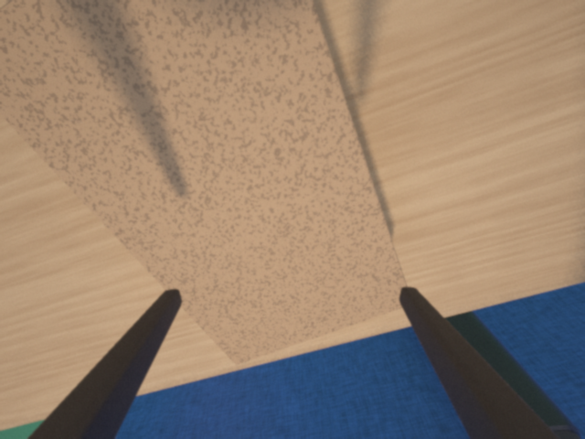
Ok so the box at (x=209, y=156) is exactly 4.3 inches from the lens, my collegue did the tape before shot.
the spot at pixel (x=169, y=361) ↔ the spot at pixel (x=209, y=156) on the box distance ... 8.7 inches.
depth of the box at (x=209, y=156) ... 4.3 inches.
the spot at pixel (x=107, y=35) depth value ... 3.5 inches.
